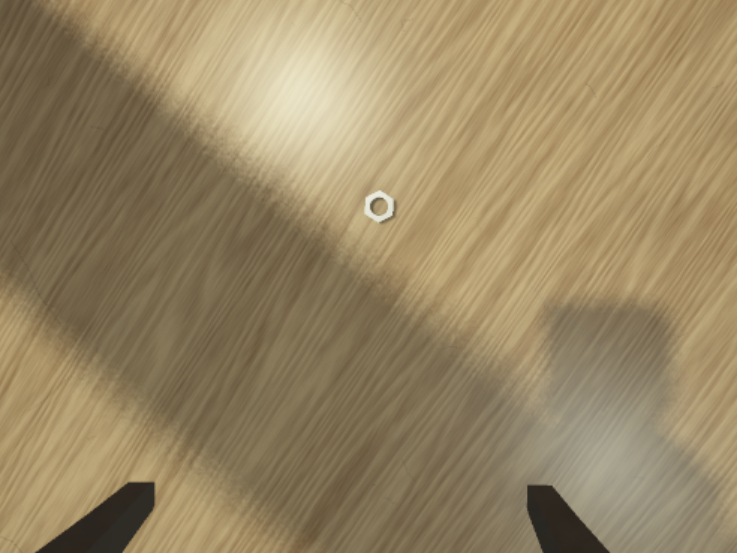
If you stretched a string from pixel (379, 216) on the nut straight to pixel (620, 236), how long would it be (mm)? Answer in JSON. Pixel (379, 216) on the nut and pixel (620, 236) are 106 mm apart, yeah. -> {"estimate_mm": 106}
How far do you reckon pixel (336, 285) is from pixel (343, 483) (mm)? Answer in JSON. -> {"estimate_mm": 91}
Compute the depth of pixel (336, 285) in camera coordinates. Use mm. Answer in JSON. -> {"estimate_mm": 254}
